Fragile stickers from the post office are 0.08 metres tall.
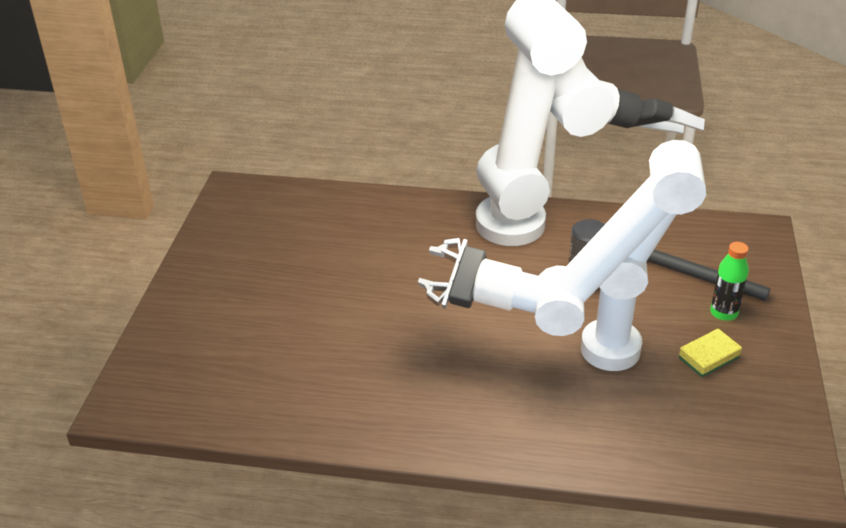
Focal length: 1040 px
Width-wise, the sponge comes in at 0.06 metres.
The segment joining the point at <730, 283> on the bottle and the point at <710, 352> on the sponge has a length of 0.13 metres.
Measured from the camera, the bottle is 1.75 metres away.
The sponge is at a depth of 1.71 metres.
